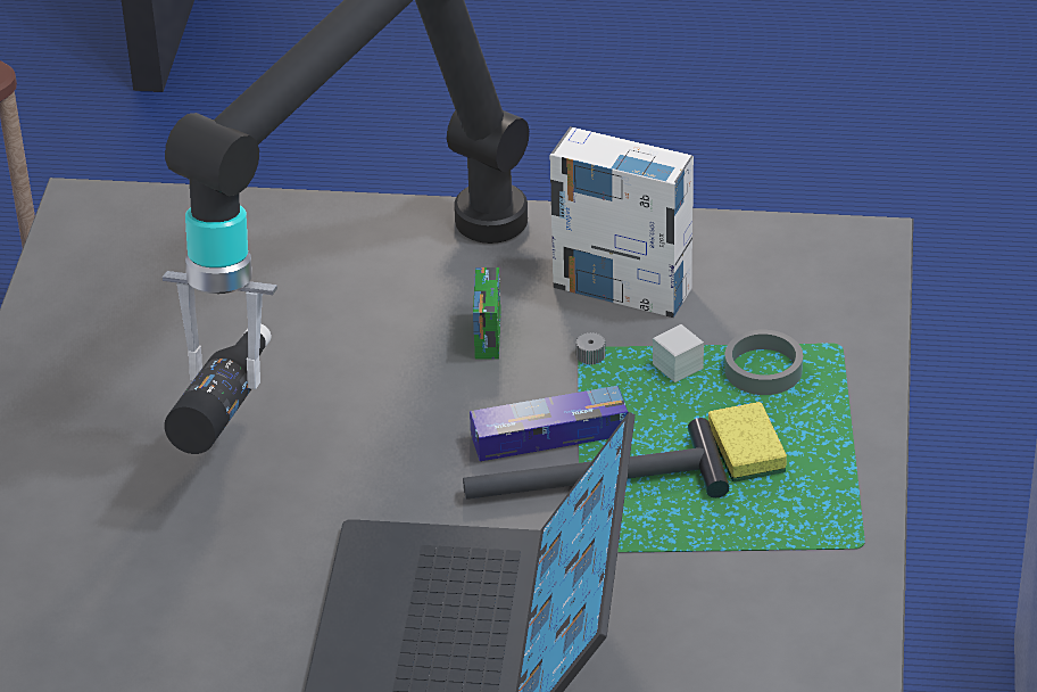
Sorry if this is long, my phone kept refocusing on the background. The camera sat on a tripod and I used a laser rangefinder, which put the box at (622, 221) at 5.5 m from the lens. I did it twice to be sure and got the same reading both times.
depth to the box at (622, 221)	5.5 m
